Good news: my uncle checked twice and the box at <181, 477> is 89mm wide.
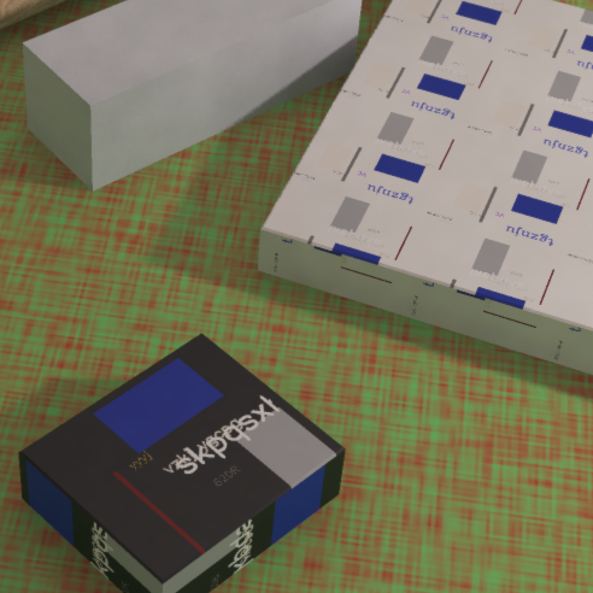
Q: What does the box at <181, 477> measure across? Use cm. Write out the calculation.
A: Physical span = 8.9 cm (given)
So the width is 8.9 cm.
